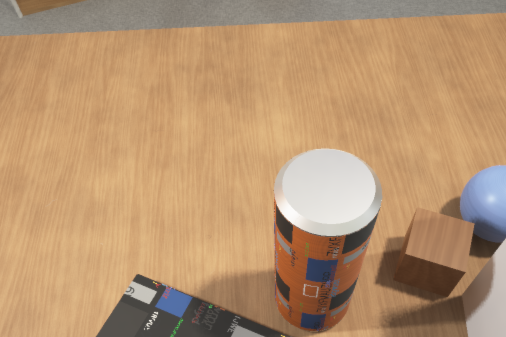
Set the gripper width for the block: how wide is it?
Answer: The block: about 4.2 centimeters.
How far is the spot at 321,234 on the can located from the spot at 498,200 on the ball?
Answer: My estimate is 17.1 centimeters.
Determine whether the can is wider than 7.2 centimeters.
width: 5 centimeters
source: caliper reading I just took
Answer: No
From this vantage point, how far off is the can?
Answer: 22.4 centimeters.
